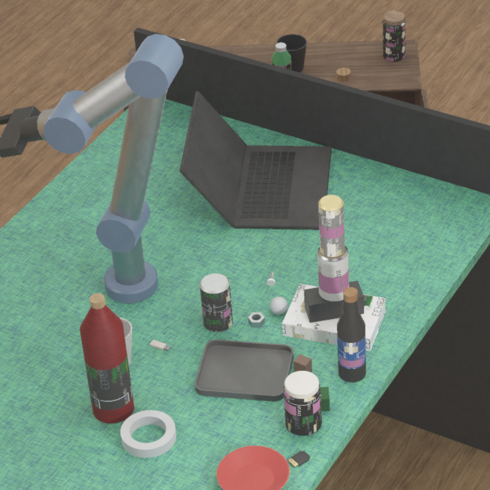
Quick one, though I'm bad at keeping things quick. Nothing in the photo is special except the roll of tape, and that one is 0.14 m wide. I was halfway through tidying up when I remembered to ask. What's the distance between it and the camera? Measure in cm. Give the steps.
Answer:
True size = 14.0 cm, as given
Edges: (120, 434), (175, 434)
Apparent size = 175 − 120 = 55 px
Focal length ≈ 1710 px
Depth = focal length × true size / apparent size = 1710 × 14.0 / 55 = 435.3 cm
